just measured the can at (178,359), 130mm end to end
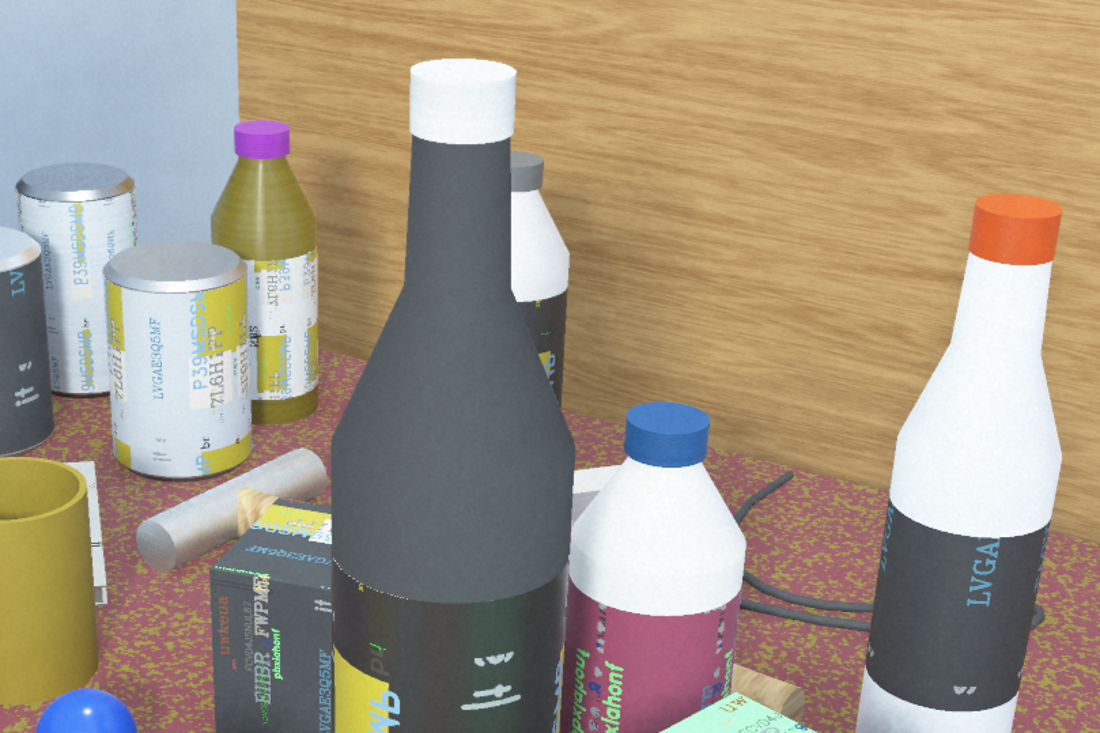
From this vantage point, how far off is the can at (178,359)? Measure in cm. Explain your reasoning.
Physical size ~ 13.0 cm (your figure)
Opposite edges: (173, 240), (185, 481)
Apparent size = sqrt((185 - 173)**2 + (481 - 240)**2) = 241 px
Focal length ~ 1920 px
Depth = focal length * physical size / apparent size = 1920 * 13.0 / 241 = 103.6 cm
